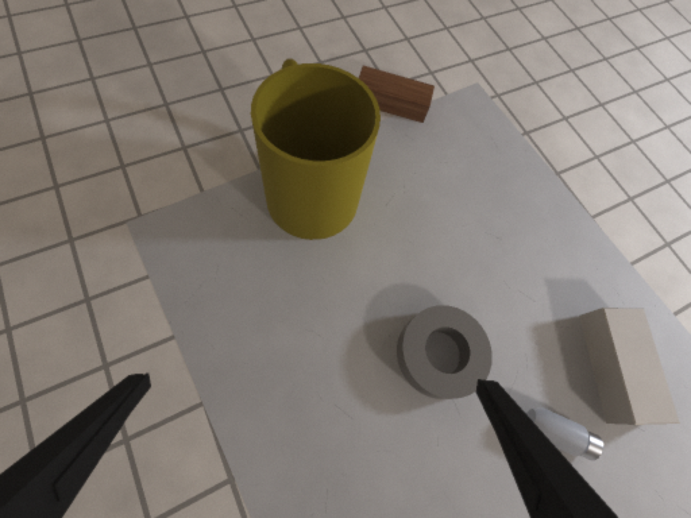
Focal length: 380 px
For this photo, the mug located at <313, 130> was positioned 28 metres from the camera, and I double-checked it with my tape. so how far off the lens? That 28 metres doesn't fit this picture. I'd estimate 0.29 metres.
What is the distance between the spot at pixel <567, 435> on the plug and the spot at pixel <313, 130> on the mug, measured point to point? 0.28 metres
